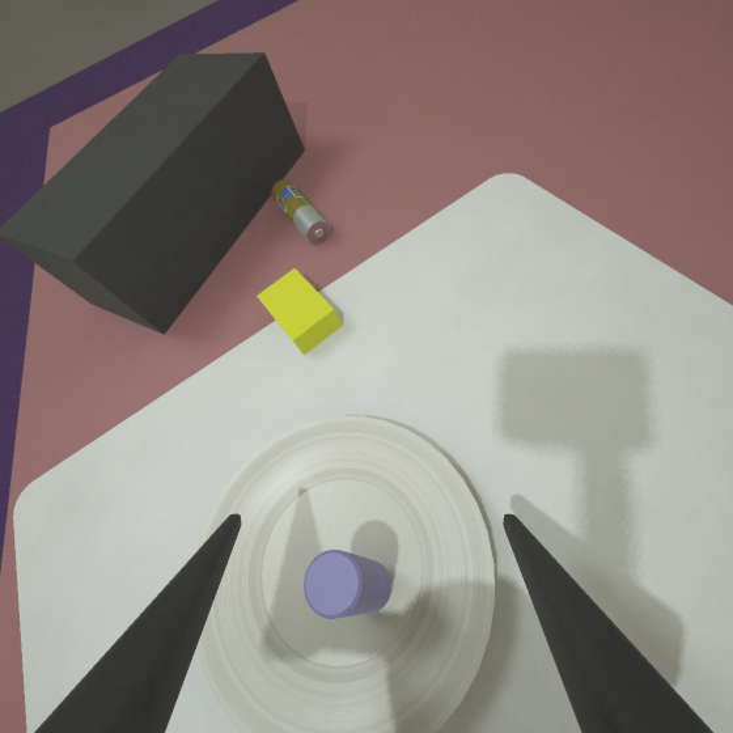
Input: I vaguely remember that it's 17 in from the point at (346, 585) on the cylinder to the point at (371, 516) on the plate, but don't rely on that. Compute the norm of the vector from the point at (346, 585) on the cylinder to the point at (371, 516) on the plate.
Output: 2.6 in
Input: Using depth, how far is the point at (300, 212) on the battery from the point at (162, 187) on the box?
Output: 3.8 in
